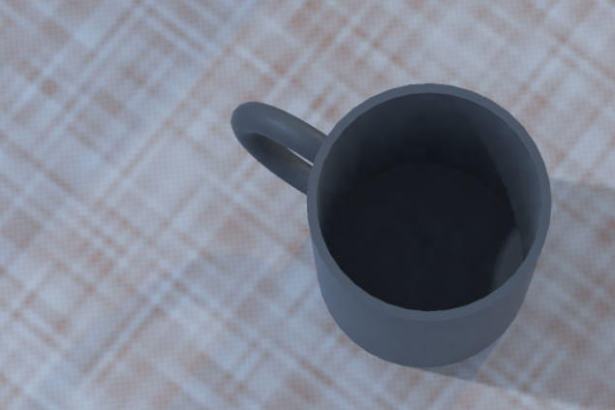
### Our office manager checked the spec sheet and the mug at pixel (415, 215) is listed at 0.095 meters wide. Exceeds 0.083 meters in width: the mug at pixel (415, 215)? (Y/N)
Y

